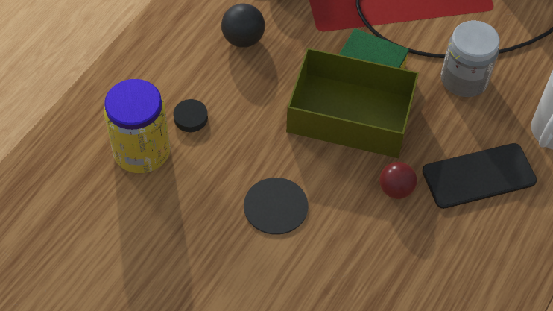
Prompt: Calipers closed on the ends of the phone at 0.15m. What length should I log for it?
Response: 0.15m.

